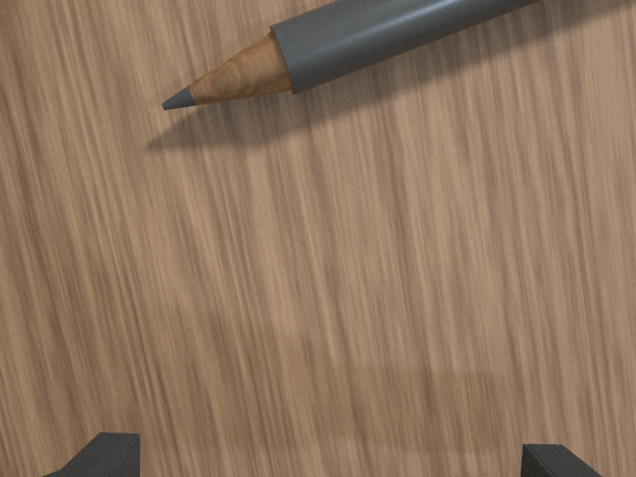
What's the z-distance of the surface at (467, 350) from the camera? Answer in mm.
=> 127mm
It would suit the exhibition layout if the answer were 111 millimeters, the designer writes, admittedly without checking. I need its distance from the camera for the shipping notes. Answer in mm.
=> 127mm
